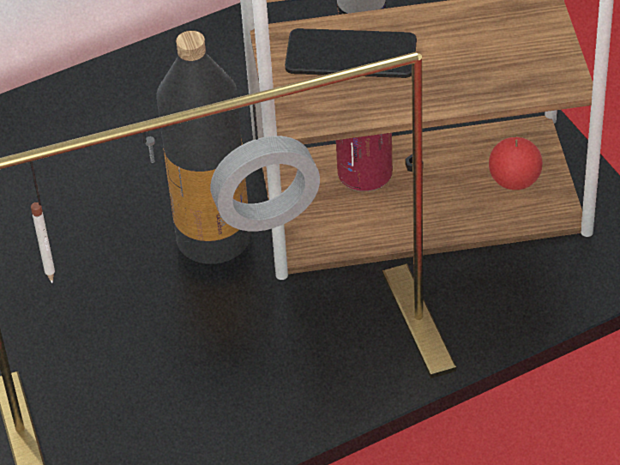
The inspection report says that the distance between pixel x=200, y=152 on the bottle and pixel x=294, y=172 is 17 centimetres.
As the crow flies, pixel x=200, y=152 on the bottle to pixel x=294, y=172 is 17 centimetres.
